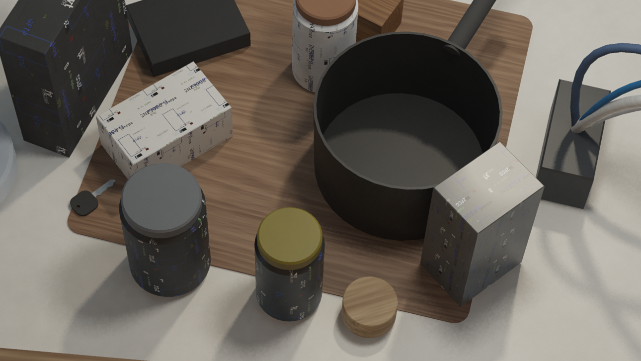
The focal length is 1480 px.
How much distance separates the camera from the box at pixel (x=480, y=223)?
4.7 ft
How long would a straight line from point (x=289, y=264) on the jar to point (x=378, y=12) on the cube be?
1.3 ft
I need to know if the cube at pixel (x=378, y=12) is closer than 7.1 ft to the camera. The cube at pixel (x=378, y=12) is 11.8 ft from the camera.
No
